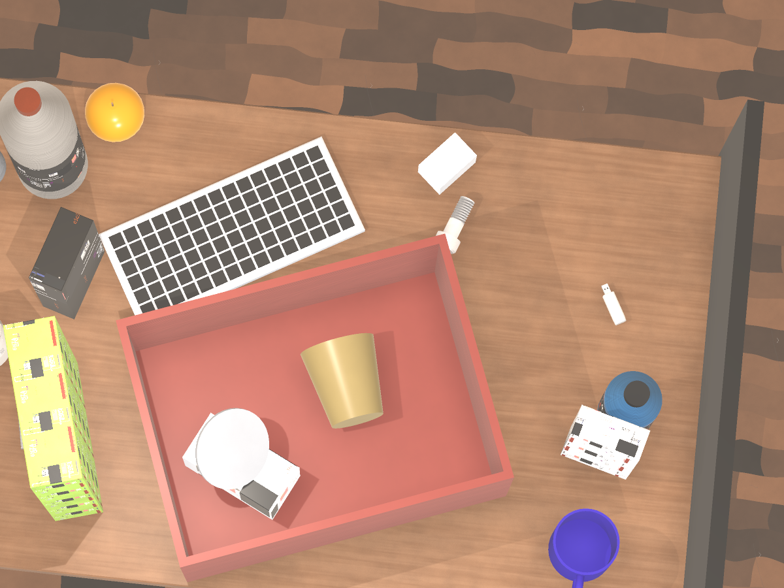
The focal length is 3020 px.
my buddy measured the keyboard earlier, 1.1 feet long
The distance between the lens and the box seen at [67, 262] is 12.9 feet.
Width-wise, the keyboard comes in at 0.5 feet.
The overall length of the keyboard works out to 1.1 feet.
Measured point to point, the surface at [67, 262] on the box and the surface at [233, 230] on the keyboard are 1 foot apart.
